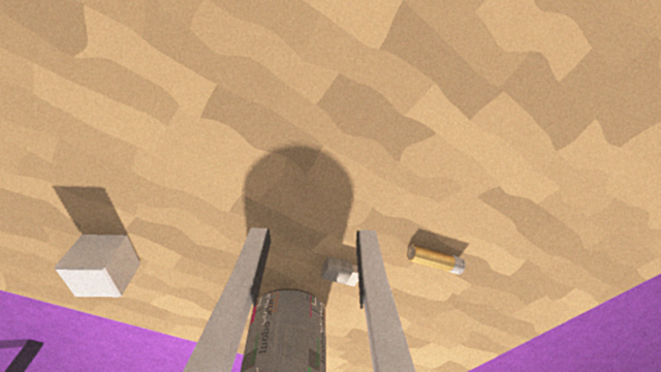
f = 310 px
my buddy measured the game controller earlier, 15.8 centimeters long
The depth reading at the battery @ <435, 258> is 26.1 centimeters.
